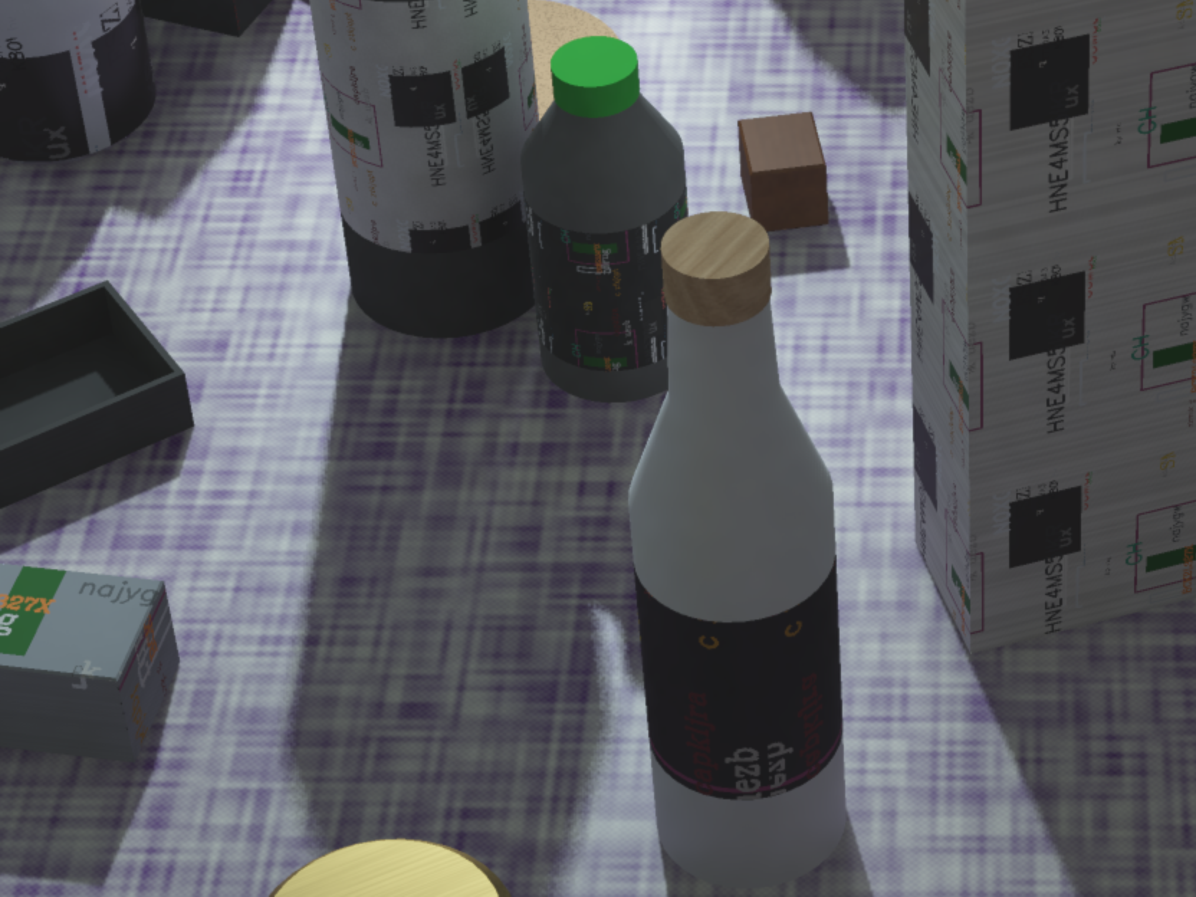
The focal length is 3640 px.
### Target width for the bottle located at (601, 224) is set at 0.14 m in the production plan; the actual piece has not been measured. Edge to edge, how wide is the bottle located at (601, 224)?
0.06 m

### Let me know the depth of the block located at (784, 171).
1.36 m

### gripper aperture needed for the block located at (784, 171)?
0.03 m

